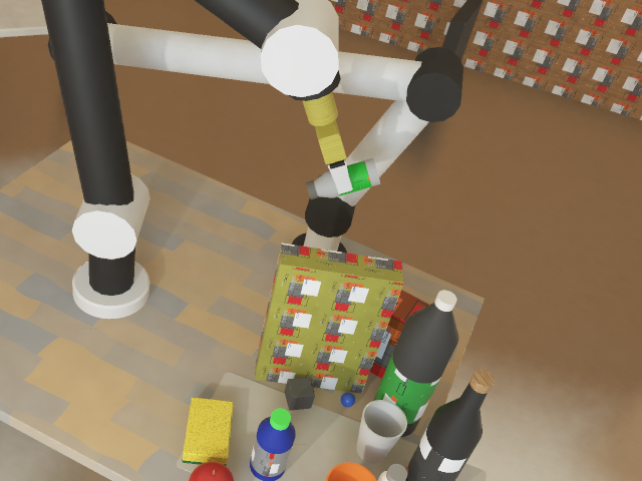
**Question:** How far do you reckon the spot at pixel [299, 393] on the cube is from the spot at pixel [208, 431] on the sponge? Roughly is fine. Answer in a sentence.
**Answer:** Measured in 3D, the distance from the spot at pixel [299, 393] on the cube to the spot at pixel [208, 431] on the sponge is 17 cm.

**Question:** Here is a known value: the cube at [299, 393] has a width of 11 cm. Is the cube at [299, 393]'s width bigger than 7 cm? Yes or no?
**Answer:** yes

